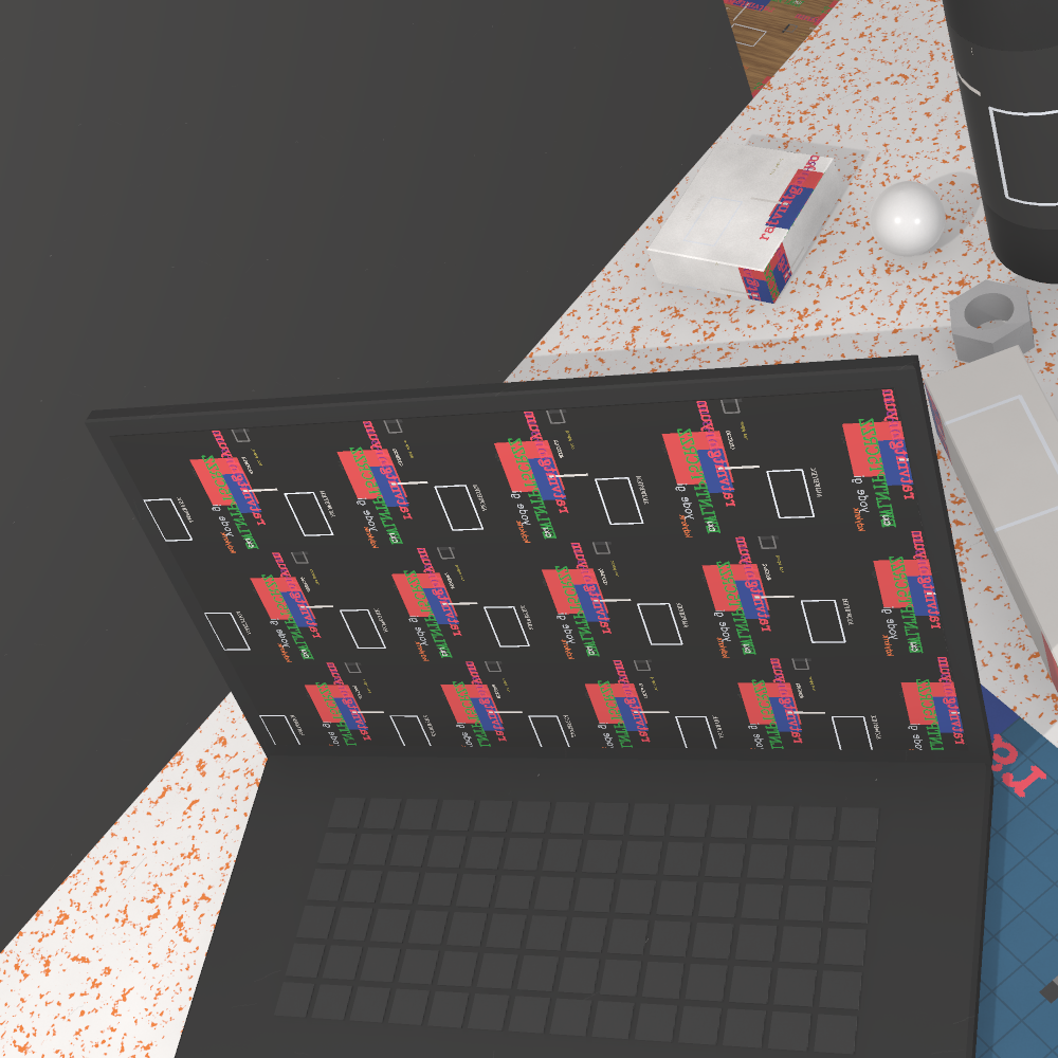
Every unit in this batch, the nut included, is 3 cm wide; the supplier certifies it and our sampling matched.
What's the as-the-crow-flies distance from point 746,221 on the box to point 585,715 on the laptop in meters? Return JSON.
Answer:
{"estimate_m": 0.254}
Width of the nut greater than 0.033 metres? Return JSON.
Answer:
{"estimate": false}
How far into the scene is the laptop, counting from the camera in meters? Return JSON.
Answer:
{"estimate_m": 0.68}
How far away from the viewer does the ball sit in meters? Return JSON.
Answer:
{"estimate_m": 0.786}
